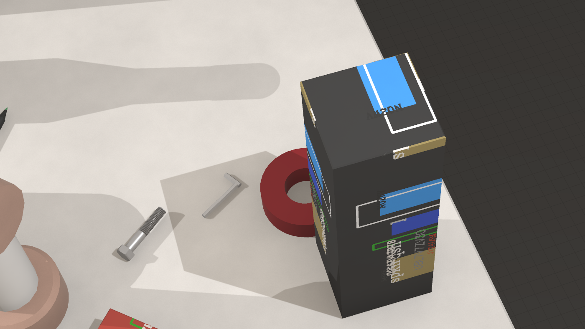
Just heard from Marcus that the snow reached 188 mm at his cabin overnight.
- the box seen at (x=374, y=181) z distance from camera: 654 mm
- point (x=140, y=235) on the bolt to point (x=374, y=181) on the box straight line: 253 mm
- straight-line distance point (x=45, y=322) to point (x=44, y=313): 10 mm
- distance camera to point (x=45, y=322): 792 mm
